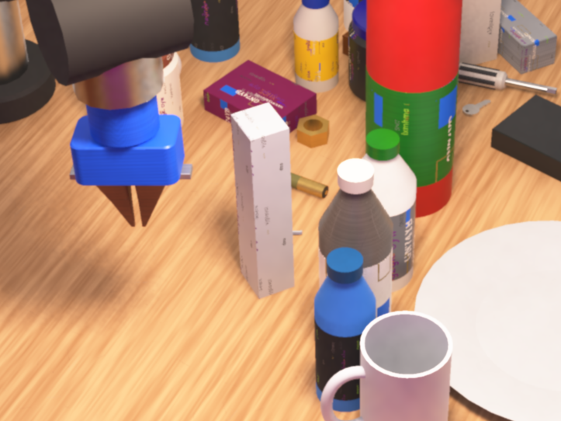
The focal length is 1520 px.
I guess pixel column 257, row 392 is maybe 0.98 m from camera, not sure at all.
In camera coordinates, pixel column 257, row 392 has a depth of 1.34 m.
